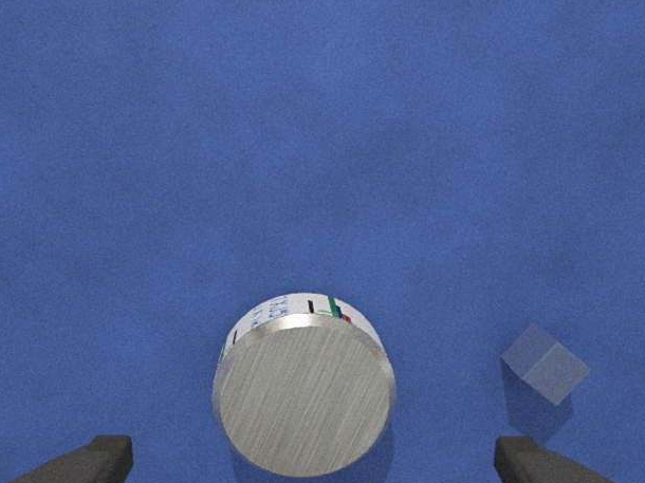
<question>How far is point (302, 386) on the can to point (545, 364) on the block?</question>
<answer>Approximately 4.6 inches</answer>
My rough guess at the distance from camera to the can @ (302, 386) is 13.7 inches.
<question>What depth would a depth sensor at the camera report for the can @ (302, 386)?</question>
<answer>Approximately 9 inches</answer>
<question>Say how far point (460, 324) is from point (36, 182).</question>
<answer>Approximately 8.5 inches</answer>
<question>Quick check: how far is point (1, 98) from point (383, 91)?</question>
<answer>Approximately 6.6 inches</answer>
